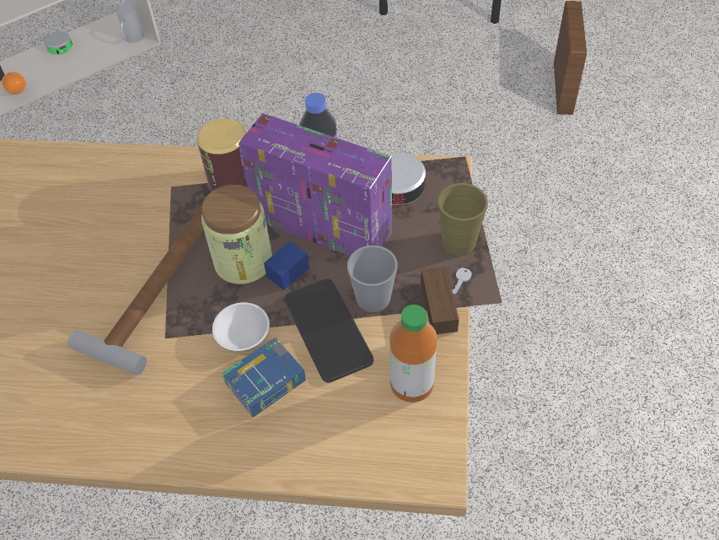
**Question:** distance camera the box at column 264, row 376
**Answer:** 1098 mm

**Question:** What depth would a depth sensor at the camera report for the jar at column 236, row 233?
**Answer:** 1130 mm

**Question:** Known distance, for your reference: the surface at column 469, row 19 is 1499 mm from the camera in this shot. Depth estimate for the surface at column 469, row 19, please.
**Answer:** 1499 mm

